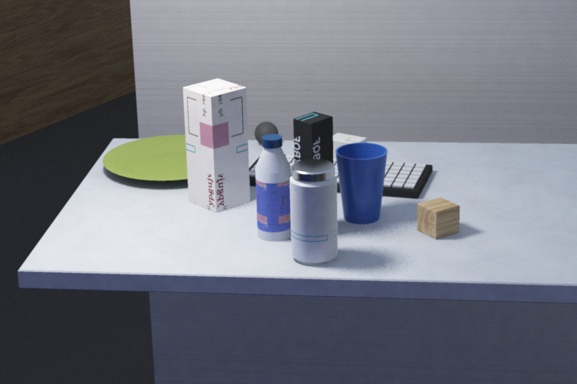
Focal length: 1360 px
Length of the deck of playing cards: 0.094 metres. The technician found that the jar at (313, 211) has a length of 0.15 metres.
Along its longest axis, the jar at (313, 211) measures 0.15 metres.
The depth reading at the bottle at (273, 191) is 2 metres.
